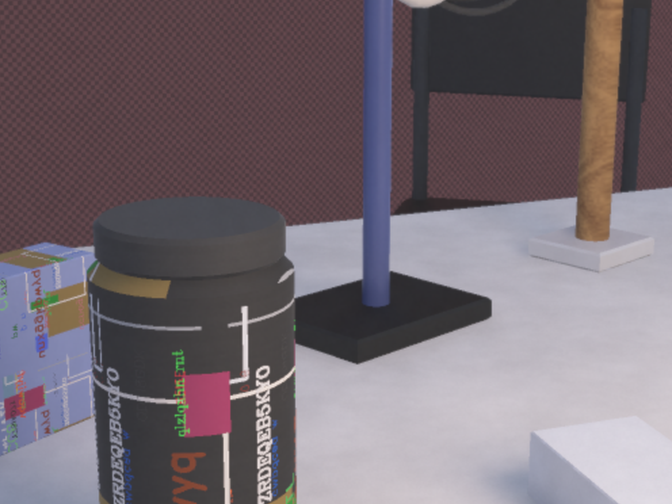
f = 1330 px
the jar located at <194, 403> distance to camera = 0.482 metres.
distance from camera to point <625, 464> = 0.561 metres.
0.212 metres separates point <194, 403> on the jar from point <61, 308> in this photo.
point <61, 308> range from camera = 0.675 metres.
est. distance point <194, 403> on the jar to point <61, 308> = 0.212 metres.
